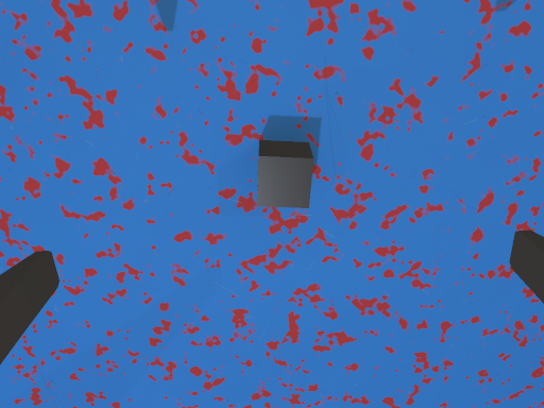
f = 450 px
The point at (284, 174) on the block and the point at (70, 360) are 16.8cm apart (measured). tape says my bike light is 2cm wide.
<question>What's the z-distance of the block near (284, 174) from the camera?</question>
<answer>18.2cm</answer>
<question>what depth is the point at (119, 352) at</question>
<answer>24.8cm</answer>
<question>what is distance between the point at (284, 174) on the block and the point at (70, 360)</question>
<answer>16.8cm</answer>
